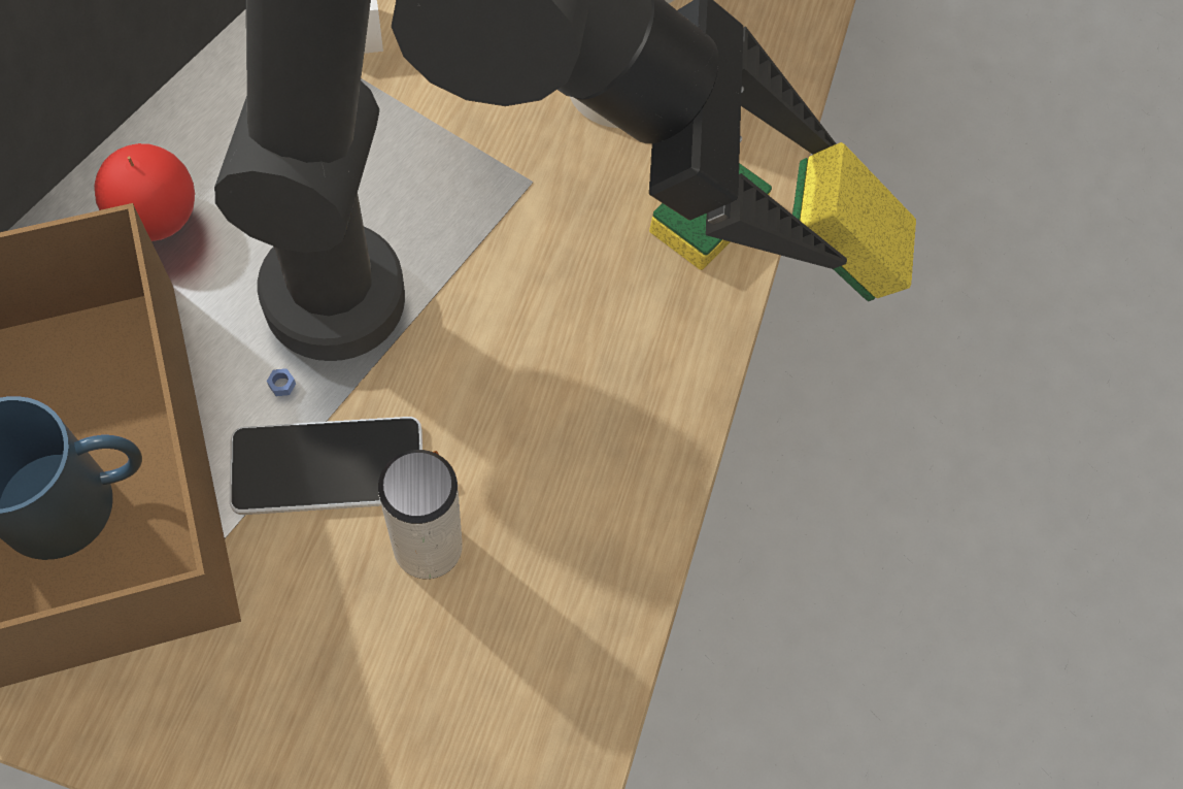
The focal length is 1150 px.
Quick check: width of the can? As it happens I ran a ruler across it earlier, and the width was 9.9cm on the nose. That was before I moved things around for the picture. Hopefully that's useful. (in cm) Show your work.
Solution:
Physical span = 9.9 cm (from the question)
Answer: 9.9 cm
